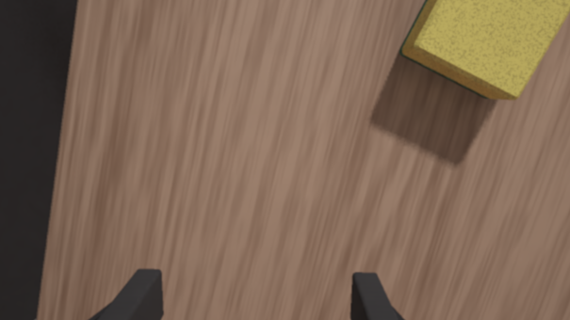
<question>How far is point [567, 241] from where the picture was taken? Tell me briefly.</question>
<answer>24.3 cm from the camera.</answer>
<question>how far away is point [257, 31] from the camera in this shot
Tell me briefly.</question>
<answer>Somewhere near 22.7 cm.</answer>
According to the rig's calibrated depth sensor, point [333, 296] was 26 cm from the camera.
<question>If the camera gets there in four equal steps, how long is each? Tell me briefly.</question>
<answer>That would be 6.5 cm.</answer>
